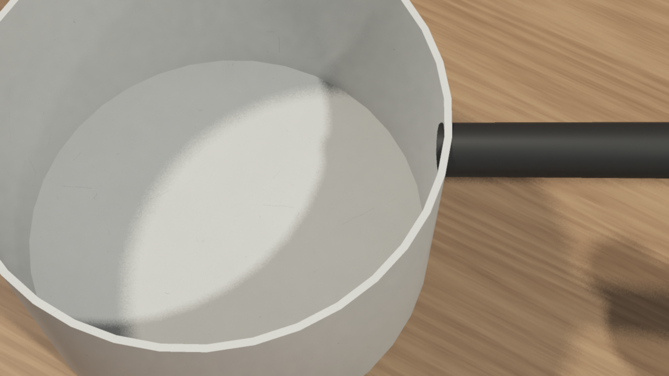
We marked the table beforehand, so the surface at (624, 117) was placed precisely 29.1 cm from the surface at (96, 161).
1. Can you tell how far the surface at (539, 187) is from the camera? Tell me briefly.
Depth: 69.2 cm.
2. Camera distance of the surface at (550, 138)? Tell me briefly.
55.2 cm.
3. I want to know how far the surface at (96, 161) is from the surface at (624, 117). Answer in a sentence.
The stated value is 29.1 cm.
